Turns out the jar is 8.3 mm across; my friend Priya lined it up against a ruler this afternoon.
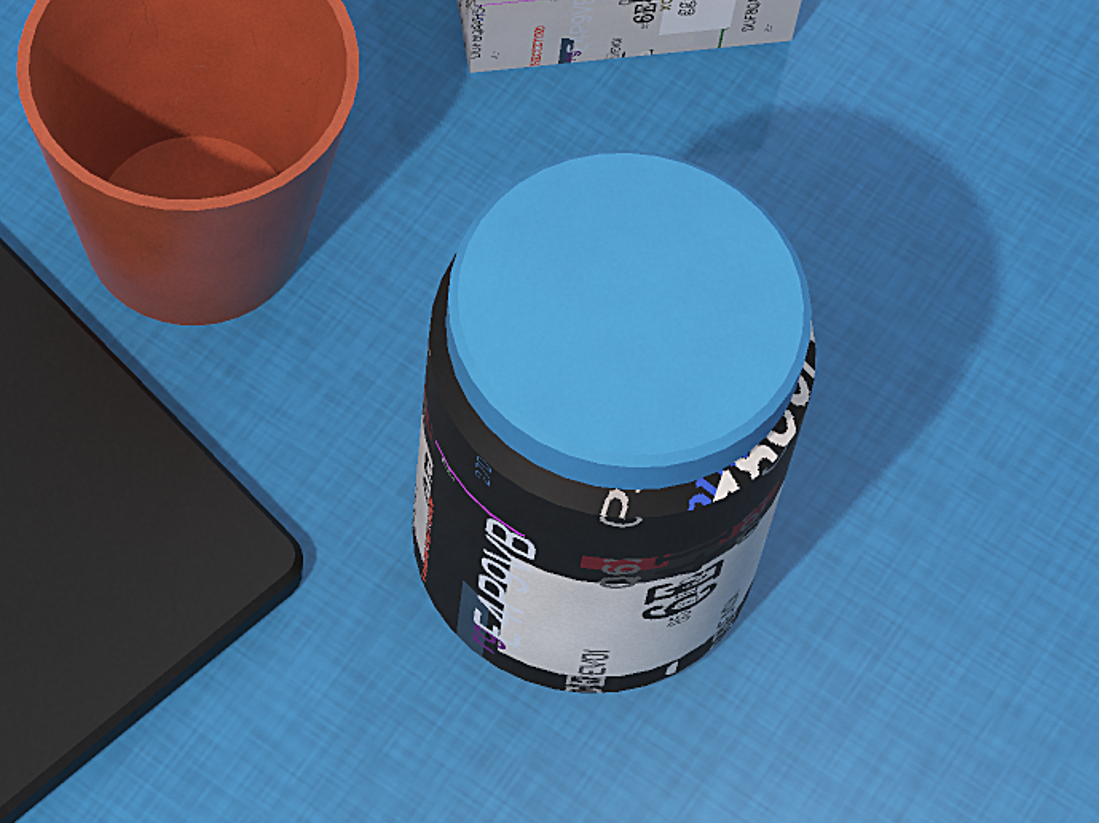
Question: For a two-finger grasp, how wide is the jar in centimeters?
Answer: 8.3 mm can't be right. It looks like about 8.3 cm.

